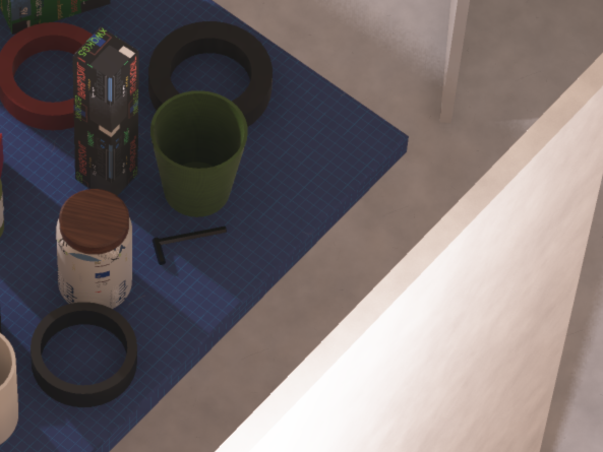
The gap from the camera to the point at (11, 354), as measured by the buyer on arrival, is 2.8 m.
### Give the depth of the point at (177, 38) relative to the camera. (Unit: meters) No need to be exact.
3.1

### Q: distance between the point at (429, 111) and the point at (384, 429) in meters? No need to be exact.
1.3

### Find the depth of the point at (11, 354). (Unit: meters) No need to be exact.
2.8

